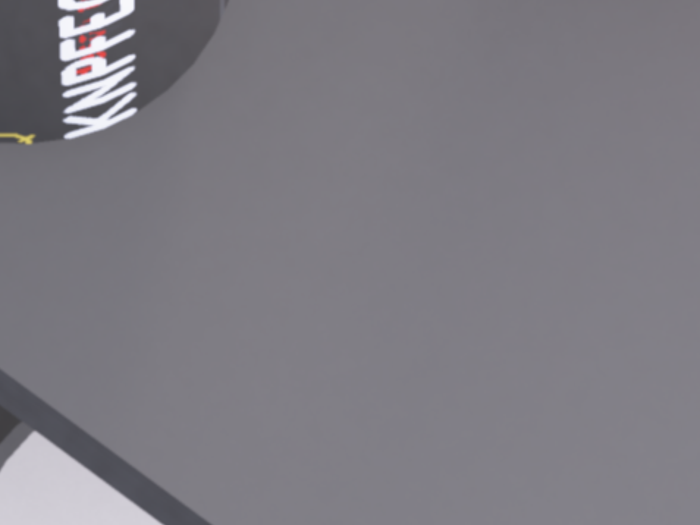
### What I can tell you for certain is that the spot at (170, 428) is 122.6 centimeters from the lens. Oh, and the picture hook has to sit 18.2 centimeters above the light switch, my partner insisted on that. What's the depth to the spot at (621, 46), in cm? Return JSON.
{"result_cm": 124.9}

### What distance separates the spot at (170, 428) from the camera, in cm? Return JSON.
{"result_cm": 122.6}

